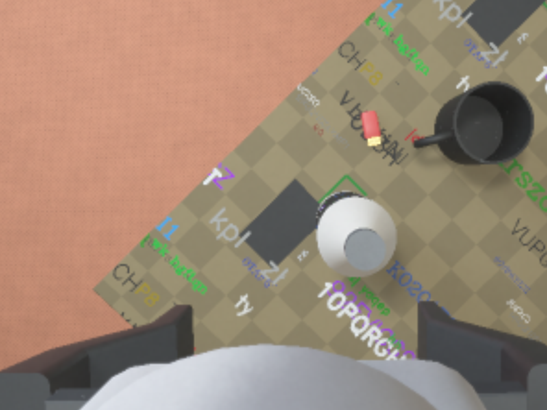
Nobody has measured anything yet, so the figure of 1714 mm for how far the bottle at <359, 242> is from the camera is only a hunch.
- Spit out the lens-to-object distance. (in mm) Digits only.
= 338
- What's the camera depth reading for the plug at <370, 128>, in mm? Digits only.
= 531
